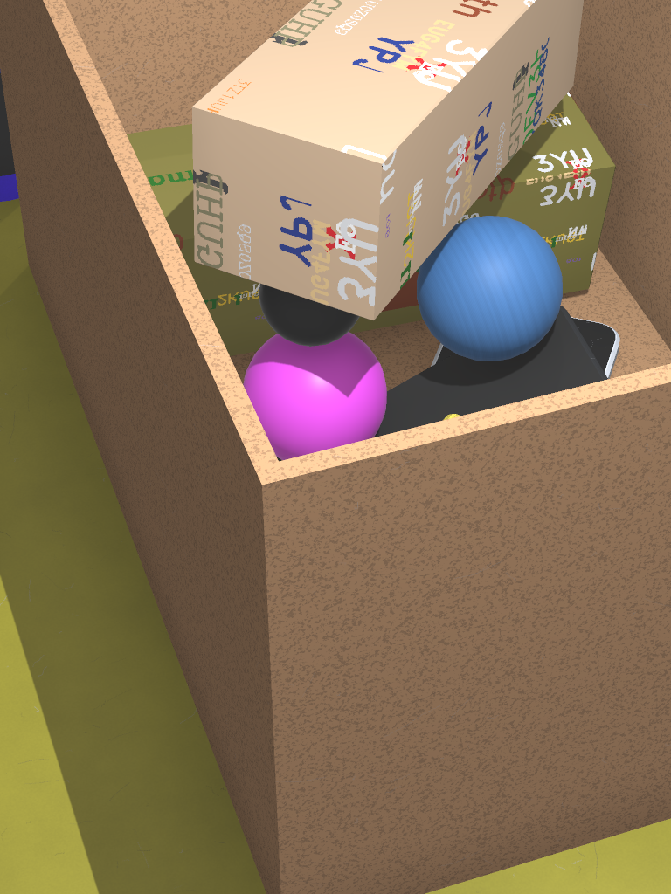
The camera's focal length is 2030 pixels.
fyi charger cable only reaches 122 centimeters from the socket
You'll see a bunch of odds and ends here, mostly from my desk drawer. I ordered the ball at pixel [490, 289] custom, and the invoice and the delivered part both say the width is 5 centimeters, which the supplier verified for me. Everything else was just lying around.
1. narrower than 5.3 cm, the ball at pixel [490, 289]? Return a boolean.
True
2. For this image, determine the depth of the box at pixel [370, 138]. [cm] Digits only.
64.1
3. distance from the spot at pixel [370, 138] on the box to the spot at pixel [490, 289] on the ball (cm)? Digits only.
9.2
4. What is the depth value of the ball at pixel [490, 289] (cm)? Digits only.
71.1
